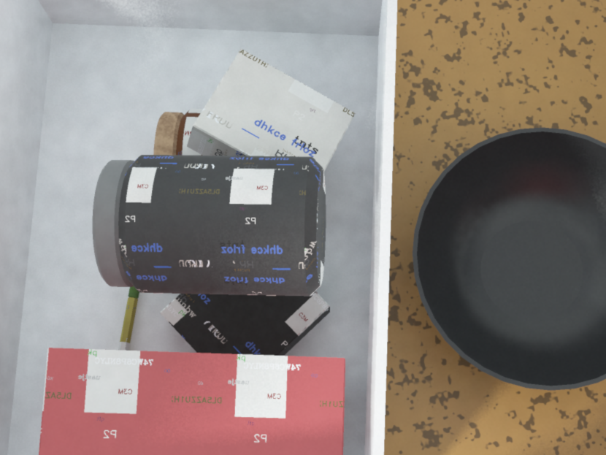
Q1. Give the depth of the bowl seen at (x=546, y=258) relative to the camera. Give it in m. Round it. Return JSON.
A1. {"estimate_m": 0.72}

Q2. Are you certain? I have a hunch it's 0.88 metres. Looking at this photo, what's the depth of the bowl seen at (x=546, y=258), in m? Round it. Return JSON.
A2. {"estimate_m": 0.72}

